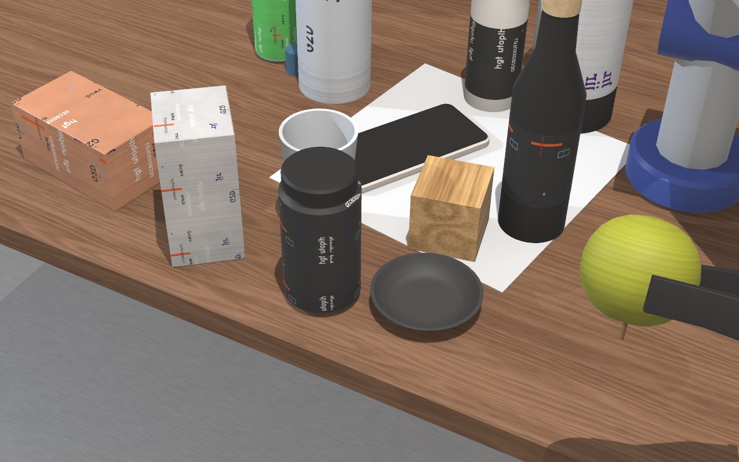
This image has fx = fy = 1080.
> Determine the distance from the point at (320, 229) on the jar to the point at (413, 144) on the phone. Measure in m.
0.258
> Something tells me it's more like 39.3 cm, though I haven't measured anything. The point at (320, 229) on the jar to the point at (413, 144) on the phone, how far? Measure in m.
0.258
